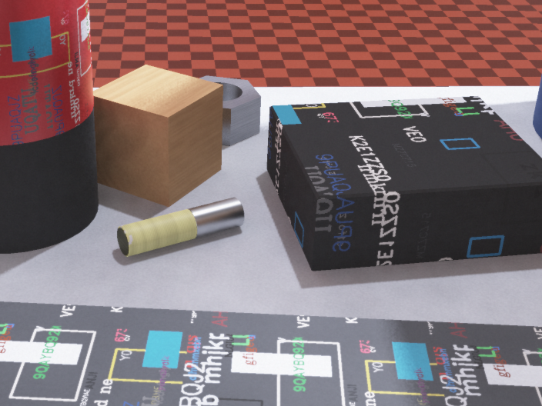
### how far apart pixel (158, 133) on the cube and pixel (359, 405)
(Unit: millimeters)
144

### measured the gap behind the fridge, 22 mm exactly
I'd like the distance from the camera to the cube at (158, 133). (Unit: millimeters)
325

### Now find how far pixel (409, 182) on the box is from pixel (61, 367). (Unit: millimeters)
133

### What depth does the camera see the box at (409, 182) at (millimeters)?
302

